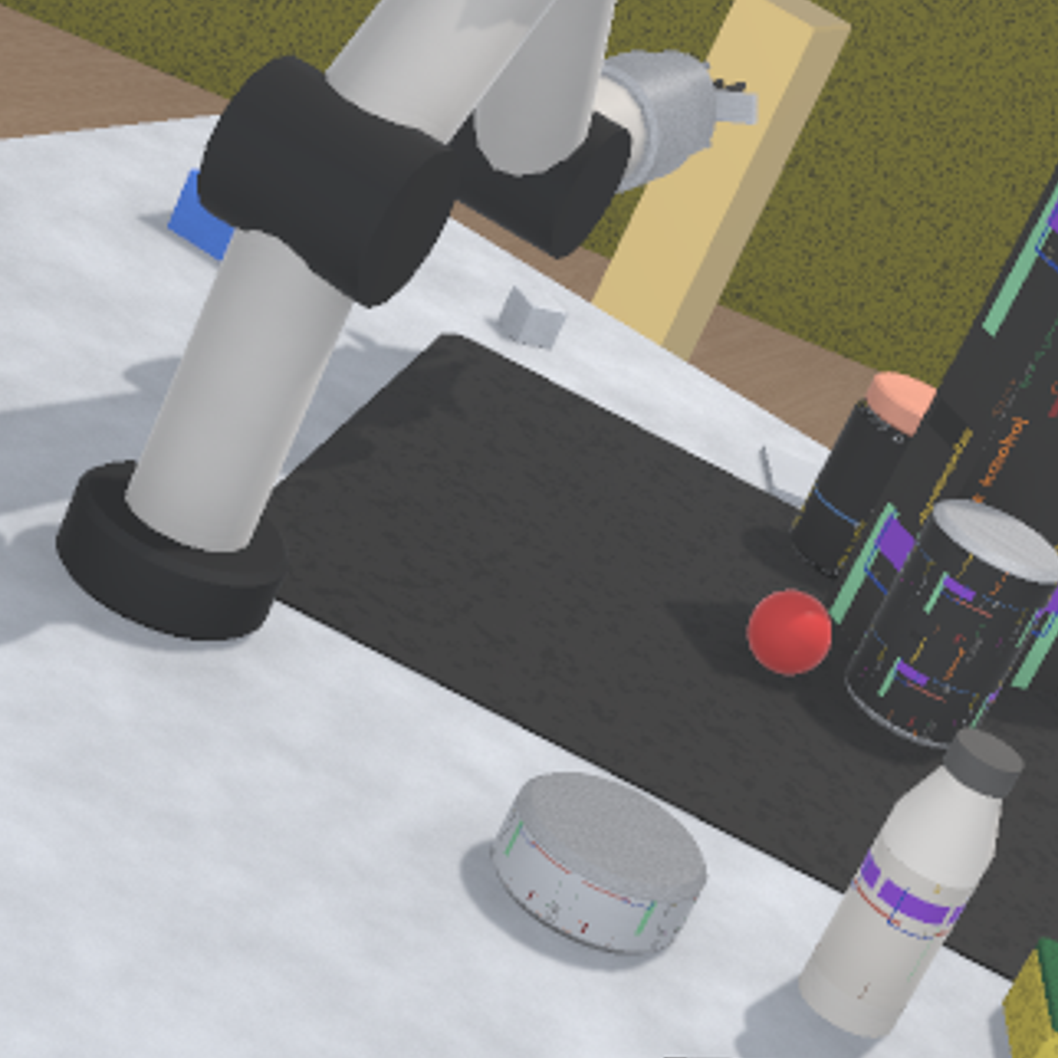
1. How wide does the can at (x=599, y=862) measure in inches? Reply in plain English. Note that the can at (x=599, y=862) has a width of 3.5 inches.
3.5 inches wide.
